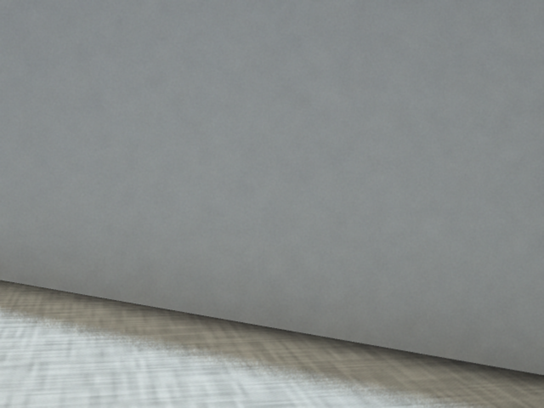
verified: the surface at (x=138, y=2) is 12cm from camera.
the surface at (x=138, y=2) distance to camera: 12cm
